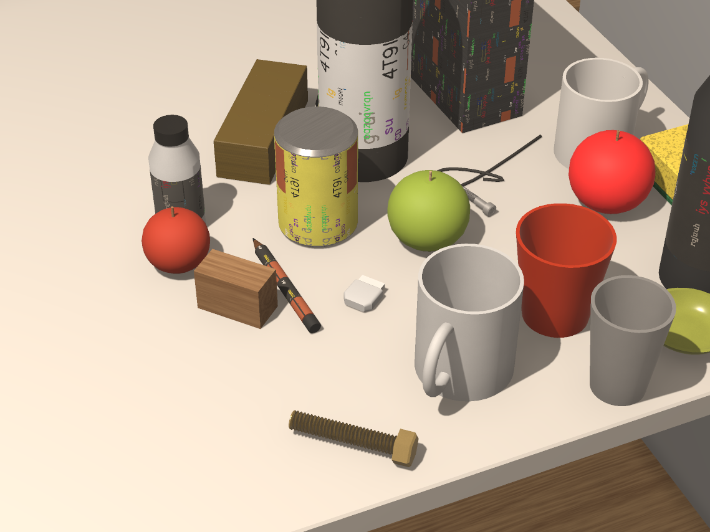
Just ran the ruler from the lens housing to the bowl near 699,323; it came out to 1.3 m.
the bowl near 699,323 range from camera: 1.3 m
